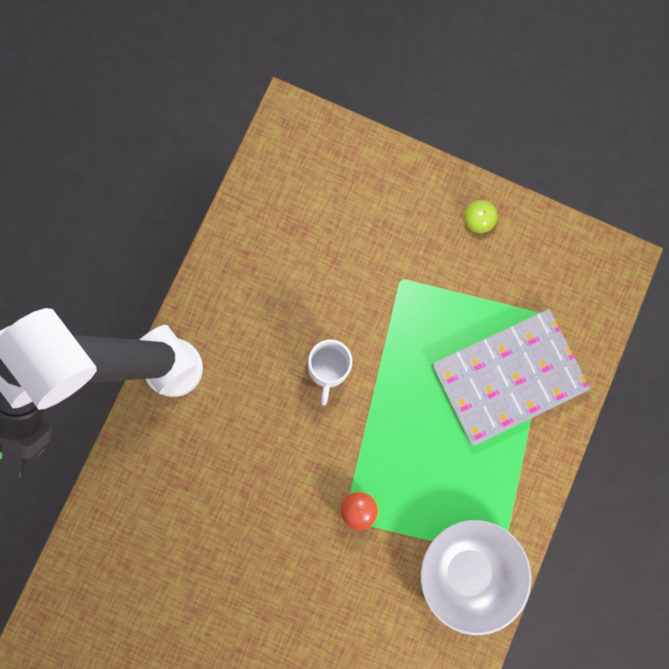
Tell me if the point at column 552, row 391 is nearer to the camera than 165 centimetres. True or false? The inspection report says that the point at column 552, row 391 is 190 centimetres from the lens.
false
